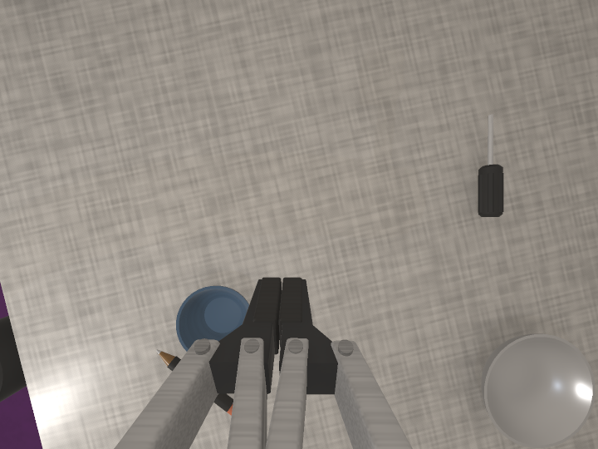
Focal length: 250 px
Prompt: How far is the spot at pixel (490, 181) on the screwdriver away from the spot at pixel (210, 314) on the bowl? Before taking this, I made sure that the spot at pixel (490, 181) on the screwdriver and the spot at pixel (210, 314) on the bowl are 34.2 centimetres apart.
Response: 34.2 centimetres.

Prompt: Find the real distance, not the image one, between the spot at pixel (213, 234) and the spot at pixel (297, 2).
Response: 28.3 centimetres.

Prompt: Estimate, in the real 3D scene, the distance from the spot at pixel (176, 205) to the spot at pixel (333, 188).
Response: 18 centimetres.

